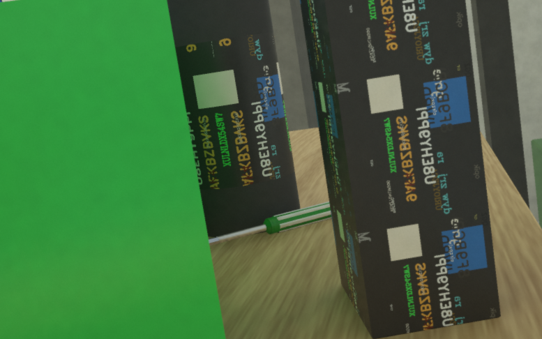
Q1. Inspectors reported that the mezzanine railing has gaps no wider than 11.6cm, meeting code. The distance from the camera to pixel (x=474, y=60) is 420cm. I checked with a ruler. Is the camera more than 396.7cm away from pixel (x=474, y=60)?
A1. Yep

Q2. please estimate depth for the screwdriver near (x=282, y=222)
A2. 65.5cm

